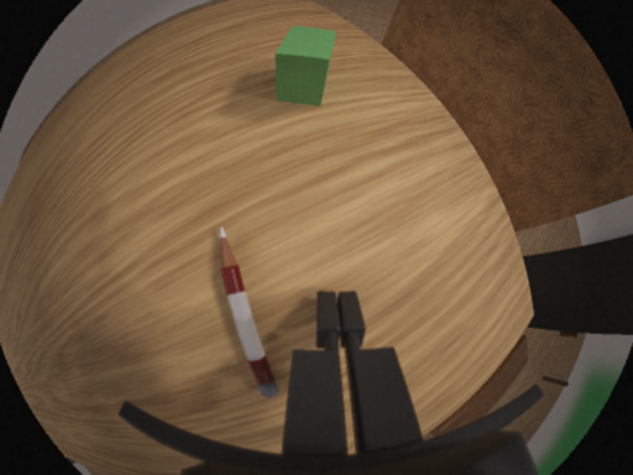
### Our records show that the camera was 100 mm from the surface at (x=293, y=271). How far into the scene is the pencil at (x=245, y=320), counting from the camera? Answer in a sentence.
The pencil at (x=245, y=320) has a depth from the camera of 85 mm.

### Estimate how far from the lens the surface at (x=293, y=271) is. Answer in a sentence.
Relative to the camera, the surface at (x=293, y=271) sits at a depth of 100 mm.

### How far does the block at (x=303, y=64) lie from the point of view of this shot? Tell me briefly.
The scene depth at the block at (x=303, y=64) is 86 mm.

